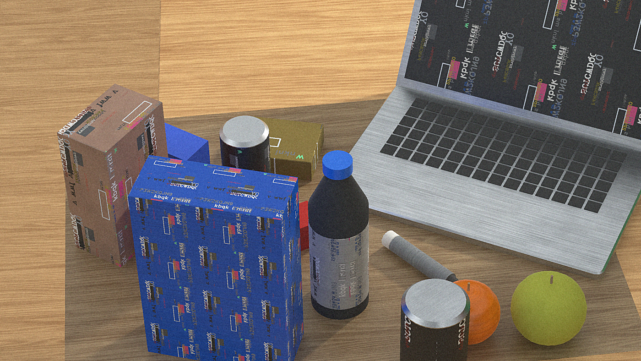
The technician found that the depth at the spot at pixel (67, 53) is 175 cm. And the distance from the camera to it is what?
175 cm.
